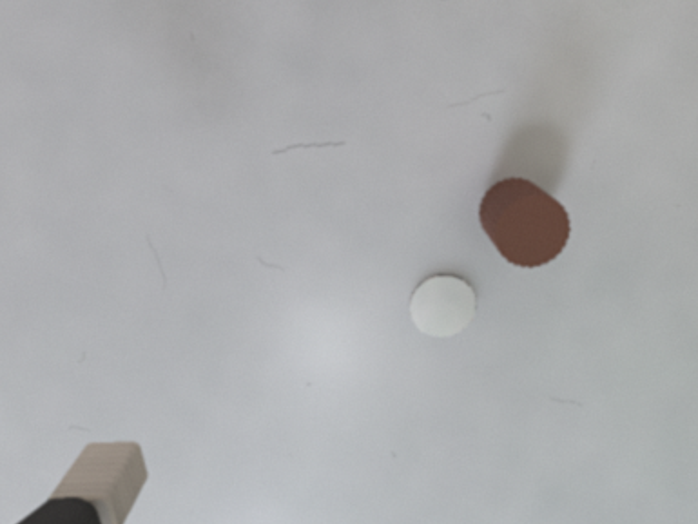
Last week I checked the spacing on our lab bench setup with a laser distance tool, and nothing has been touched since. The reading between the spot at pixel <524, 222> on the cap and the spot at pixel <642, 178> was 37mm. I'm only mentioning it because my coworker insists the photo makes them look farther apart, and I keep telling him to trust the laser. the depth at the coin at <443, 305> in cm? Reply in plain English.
The scene depth at the coin at <443, 305> is 13.9 cm.
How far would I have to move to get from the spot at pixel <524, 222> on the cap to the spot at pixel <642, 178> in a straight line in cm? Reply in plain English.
Going straight from the spot at pixel <524, 222> on the cap to the spot at pixel <642, 178> covers 3.7 cm.
